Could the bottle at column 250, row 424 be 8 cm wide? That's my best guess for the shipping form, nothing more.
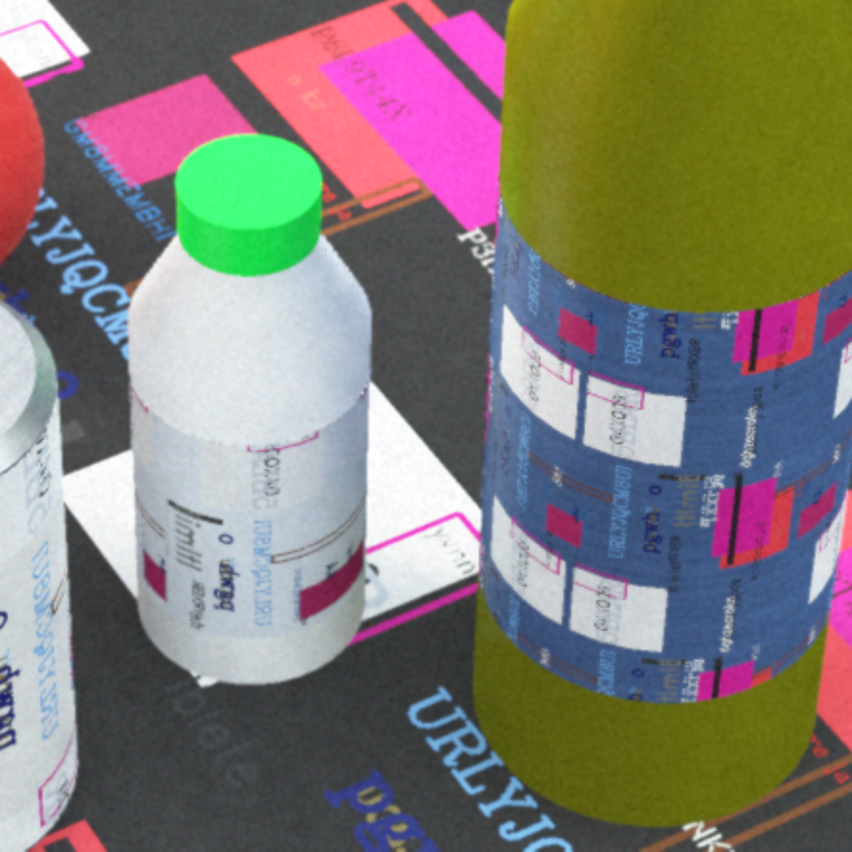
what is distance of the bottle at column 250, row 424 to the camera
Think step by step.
True size ≈ 5.1 cm
Endpoints: (131, 409), (368, 409)
Apparent size = 368 - 131 = 237 px
Focal length ≈ 3850 px
Depth = focal length · true size / apparent size = 3850 · 5.1 / 237 = 82.8 cm
